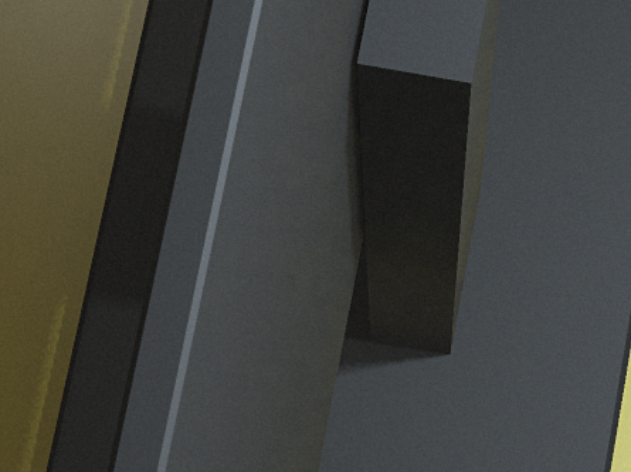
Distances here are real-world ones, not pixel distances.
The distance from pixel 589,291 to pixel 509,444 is 5.4 centimetres.
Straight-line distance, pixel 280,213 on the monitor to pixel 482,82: 19.6 centimetres.
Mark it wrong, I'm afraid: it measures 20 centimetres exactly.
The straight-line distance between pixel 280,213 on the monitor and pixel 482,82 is 20 centimetres.
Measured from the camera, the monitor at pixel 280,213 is 50.7 centimetres away.
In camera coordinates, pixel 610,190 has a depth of 88.6 centimetres.
